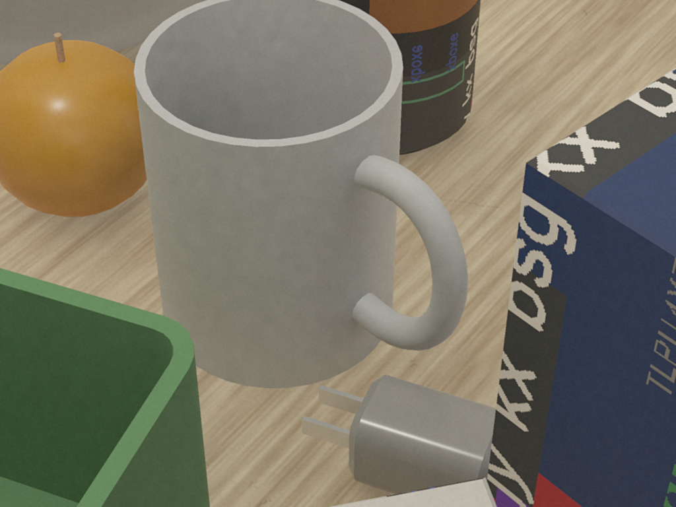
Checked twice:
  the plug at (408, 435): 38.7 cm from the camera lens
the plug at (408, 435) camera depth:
38.7 cm.
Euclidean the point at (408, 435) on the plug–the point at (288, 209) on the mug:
7.1 cm.
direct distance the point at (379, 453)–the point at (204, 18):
14.1 cm.
